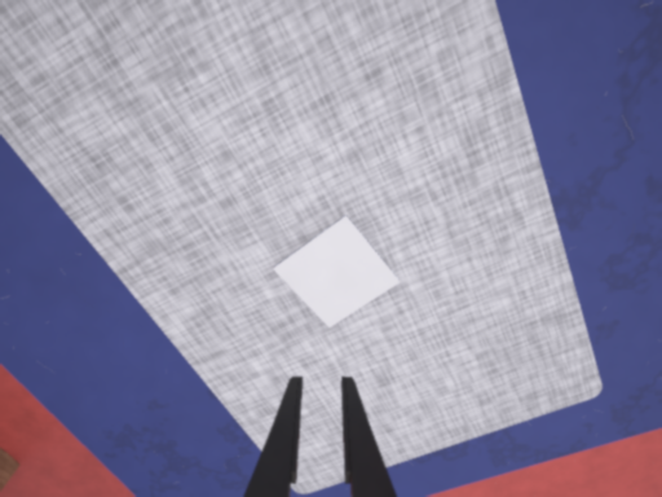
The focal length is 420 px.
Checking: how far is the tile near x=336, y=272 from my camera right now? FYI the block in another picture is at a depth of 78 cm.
25.4 cm
